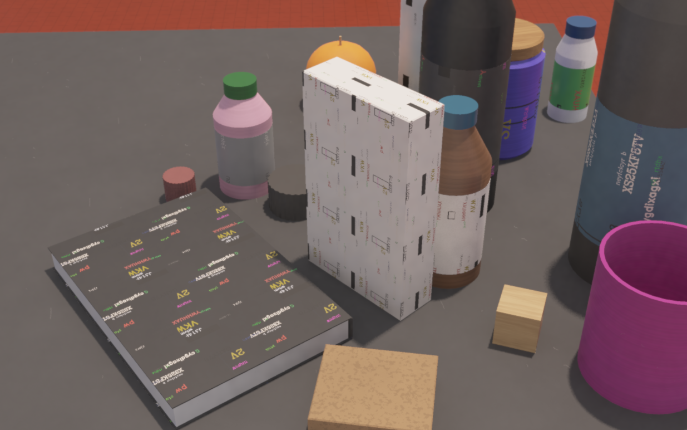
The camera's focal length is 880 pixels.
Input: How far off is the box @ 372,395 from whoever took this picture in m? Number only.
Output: 0.597
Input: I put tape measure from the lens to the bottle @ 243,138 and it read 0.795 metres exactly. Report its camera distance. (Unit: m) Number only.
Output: 0.795
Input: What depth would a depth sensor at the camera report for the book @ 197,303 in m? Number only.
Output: 0.677
